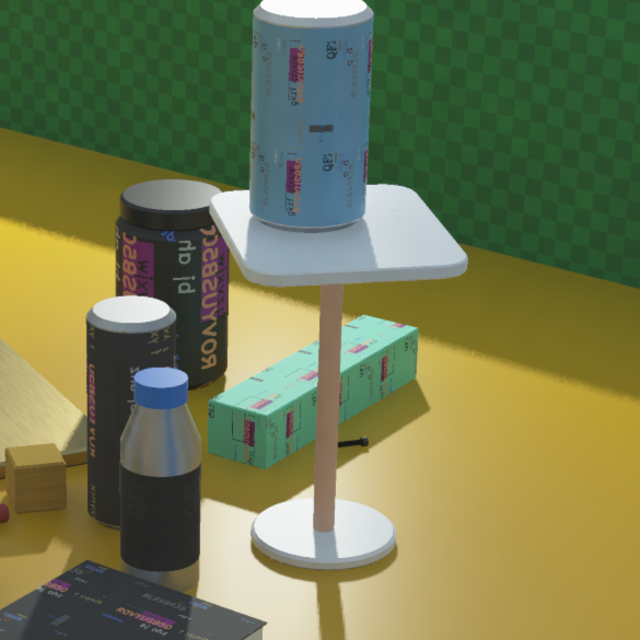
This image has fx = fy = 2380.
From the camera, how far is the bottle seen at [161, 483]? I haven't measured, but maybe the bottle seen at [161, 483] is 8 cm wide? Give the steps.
Actual span ≈ 4.5 cm
Opposite edges: (120, 480), (200, 480)
Span in the image = 200 − 120 = 80 px
Depth = focal length × actual span / span in the image = 2380 × 4.5 / 80 = 133.9 cm
